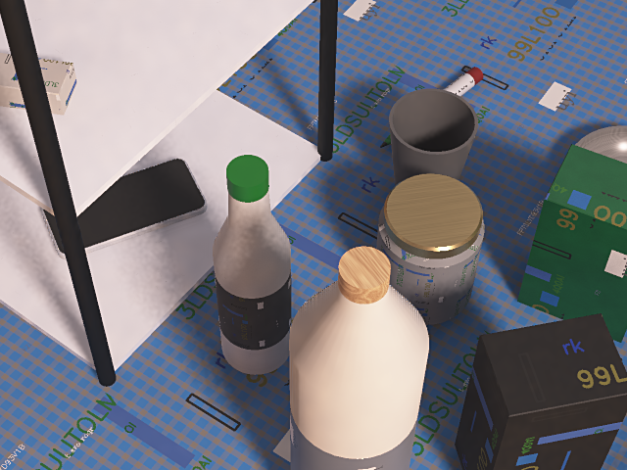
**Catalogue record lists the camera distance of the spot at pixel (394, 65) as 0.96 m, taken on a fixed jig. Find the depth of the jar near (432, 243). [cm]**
74.3 cm

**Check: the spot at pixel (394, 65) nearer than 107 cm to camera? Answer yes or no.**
yes

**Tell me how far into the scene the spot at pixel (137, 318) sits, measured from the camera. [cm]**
80.4 cm

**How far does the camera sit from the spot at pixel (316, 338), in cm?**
56.4 cm

